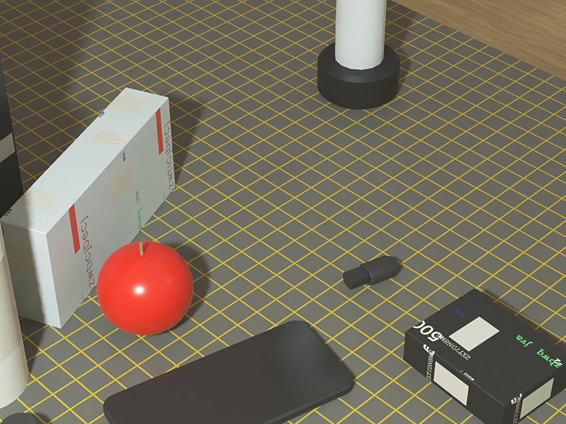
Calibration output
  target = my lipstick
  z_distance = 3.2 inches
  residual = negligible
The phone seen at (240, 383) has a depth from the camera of 32.7 inches.
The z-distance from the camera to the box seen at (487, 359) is 32.3 inches.
